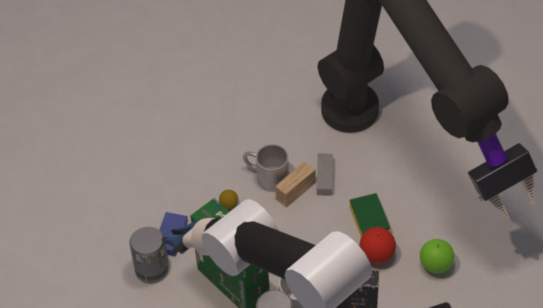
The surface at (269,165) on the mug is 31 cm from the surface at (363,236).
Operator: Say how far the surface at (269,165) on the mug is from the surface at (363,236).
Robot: 31 cm
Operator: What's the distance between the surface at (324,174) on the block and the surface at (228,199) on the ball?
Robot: It comes to 22 cm.
